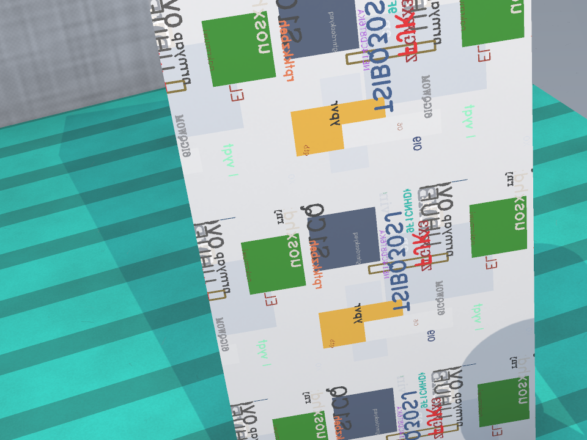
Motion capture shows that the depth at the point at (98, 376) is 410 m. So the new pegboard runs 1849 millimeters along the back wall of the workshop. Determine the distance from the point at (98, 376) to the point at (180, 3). 202 millimeters
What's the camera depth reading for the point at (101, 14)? 621 millimeters
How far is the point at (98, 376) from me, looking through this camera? 410 m can't be right. It looks like about 407 millimeters.
